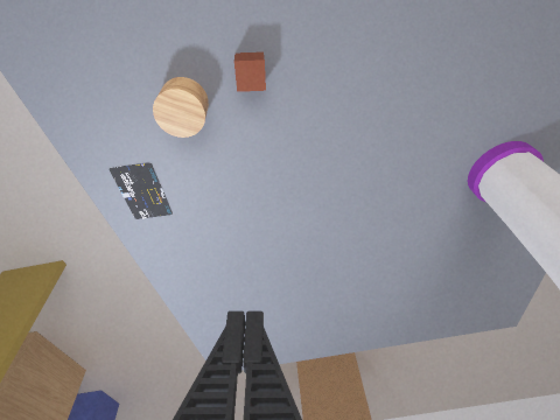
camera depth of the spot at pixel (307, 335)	699 mm
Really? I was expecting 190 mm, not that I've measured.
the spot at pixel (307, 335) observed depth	699 mm
